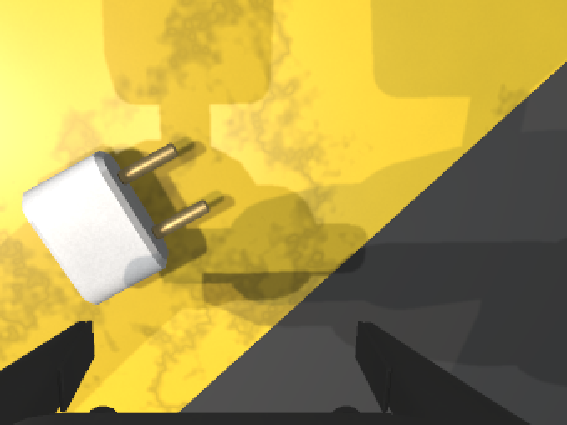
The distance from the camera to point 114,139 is 14.1 cm.
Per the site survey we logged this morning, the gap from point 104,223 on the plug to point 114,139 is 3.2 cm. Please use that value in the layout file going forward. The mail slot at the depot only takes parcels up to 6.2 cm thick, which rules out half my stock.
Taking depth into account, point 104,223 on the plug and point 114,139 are 3.2 cm apart.
